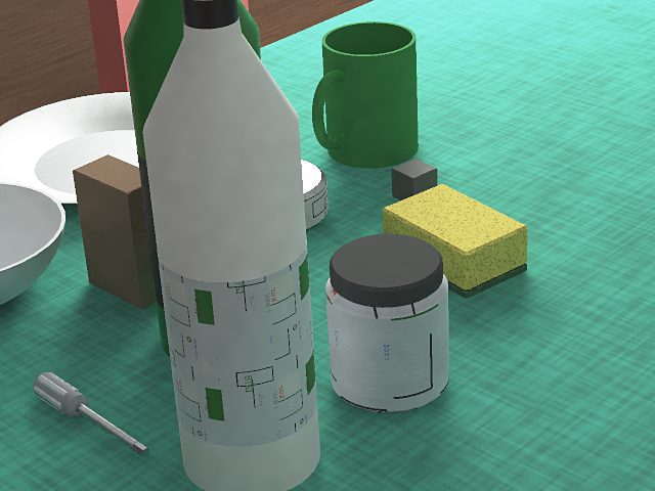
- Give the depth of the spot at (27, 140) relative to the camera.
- About 1.358 meters from the camera.
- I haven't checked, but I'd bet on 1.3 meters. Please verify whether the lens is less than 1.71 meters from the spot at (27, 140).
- yes
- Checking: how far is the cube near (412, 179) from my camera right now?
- 1.217 meters.
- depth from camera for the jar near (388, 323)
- Close to 0.935 meters.
